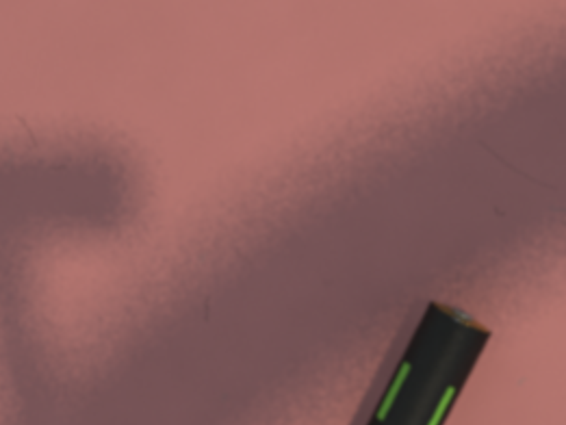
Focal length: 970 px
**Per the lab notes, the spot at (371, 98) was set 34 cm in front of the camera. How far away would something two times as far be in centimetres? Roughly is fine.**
68 cm.

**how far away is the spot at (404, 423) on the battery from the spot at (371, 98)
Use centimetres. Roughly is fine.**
11 cm.

